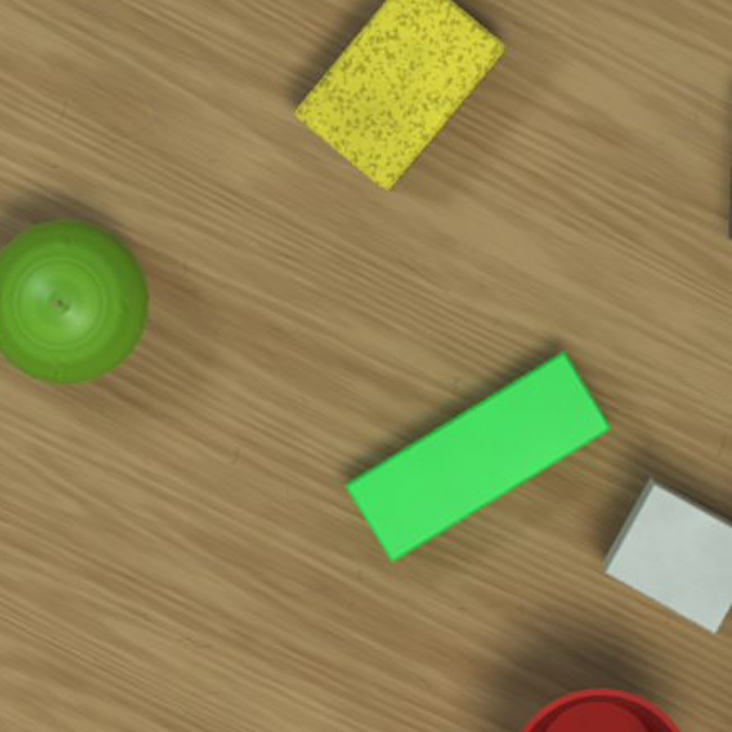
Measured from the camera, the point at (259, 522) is 2.28m away.
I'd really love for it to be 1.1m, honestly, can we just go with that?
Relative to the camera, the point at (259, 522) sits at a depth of 2.28m.
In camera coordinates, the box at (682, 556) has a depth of 2.21m.
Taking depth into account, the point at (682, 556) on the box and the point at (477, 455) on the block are 0.11m apart.
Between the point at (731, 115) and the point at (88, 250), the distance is 0.32m.
